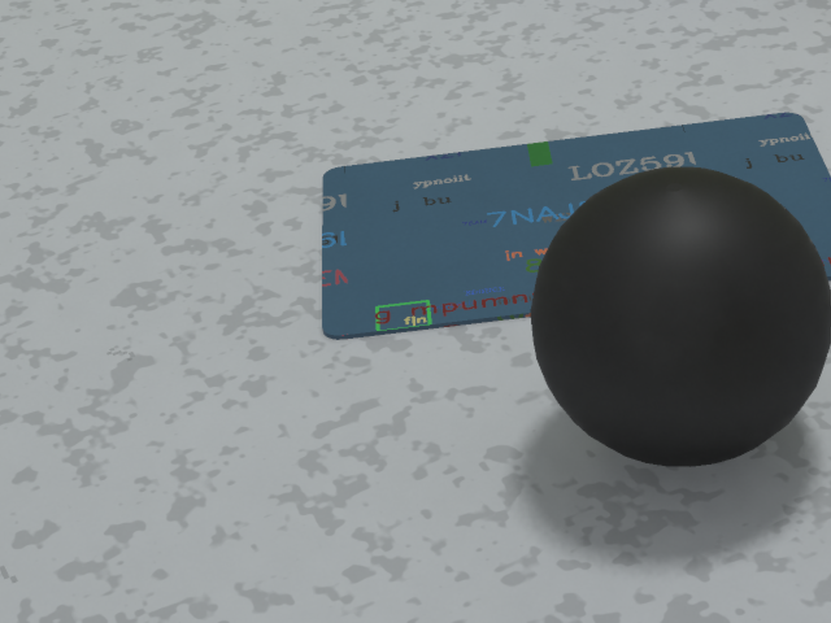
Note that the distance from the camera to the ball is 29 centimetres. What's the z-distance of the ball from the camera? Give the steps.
Depth ≈ 29.0 cm, as given
There's nothing to calculate: the depth is 29.0 cm.
